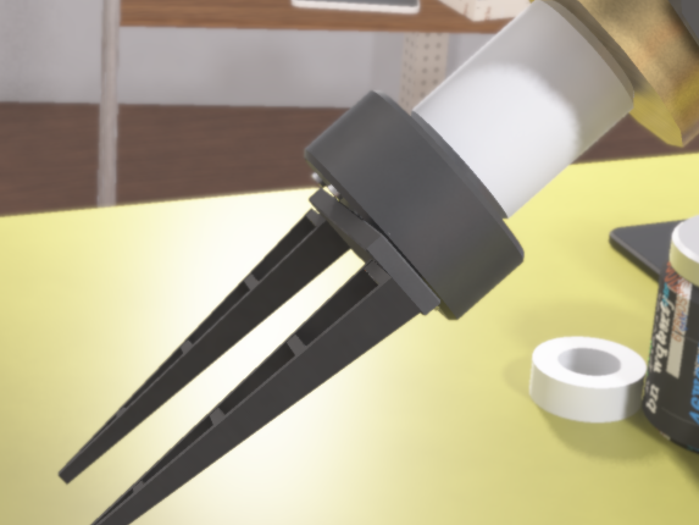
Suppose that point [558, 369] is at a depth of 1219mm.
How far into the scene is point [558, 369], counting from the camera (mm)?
1219mm.
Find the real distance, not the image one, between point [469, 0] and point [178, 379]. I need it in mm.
2155mm.
